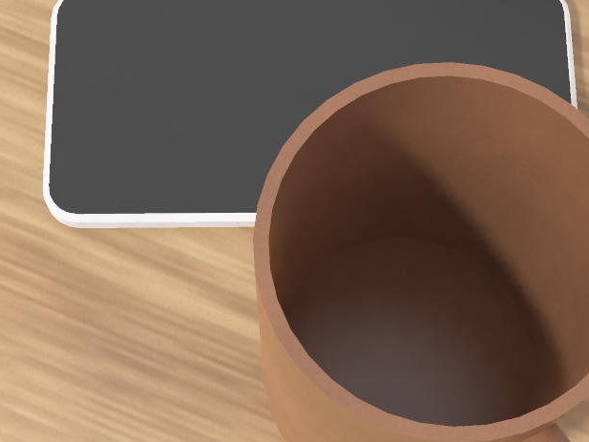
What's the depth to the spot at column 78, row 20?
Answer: 38.1cm
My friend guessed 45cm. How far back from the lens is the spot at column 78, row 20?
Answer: 38.1cm
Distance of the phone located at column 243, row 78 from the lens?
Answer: 37.6cm
